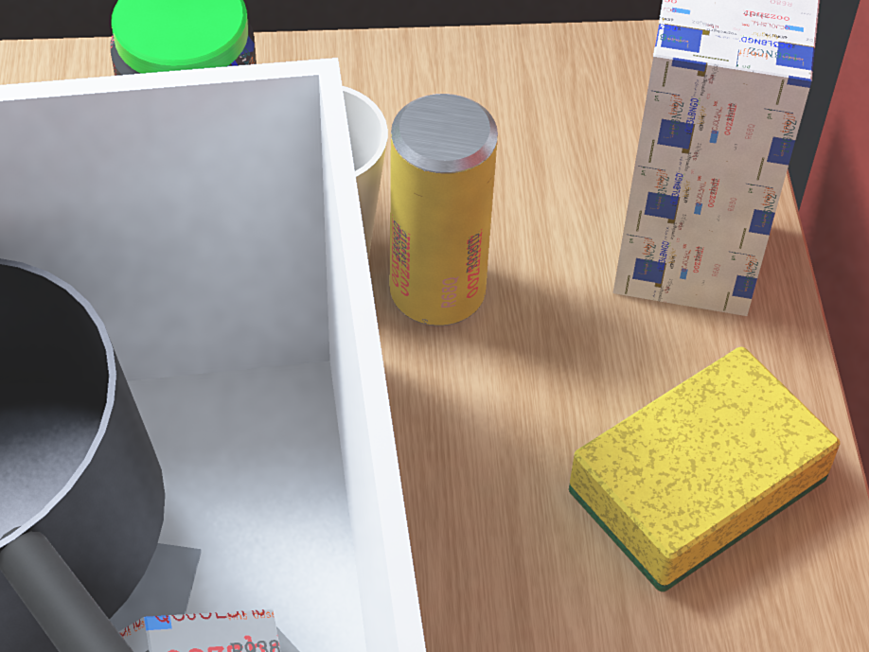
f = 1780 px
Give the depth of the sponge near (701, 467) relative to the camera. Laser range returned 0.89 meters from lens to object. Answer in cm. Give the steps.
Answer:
Depth ≈ 89.0 cm (from the question)
Answer: 89.0 cm
